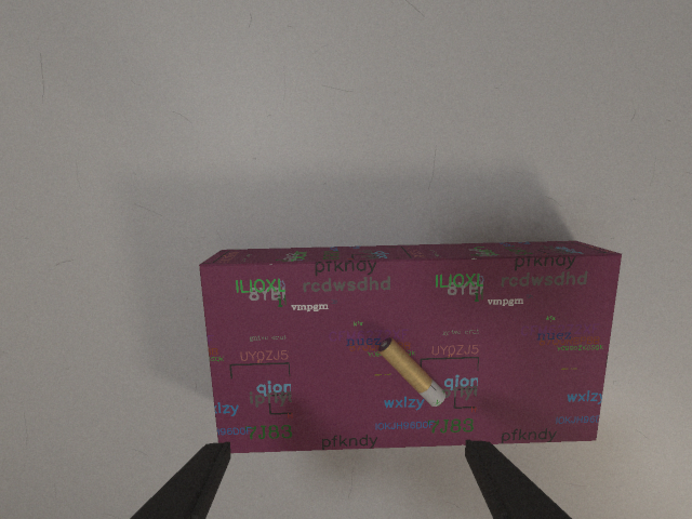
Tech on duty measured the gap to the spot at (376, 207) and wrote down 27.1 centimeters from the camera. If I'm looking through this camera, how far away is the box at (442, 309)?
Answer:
That's 23.8 centimeters.
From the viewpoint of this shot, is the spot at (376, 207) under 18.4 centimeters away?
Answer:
No
